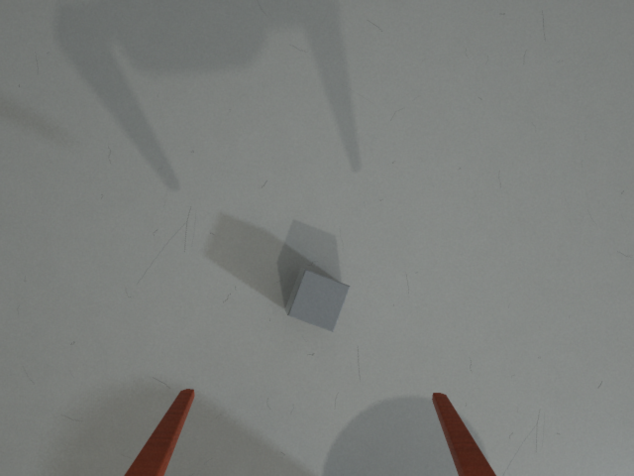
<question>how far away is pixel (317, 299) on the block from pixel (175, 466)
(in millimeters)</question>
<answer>116</answer>
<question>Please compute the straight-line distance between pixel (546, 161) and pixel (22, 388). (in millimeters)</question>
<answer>315</answer>
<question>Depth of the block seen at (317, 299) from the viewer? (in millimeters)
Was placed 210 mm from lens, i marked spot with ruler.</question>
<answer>210</answer>
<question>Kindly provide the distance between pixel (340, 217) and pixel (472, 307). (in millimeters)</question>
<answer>90</answer>
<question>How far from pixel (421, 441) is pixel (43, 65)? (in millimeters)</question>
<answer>279</answer>
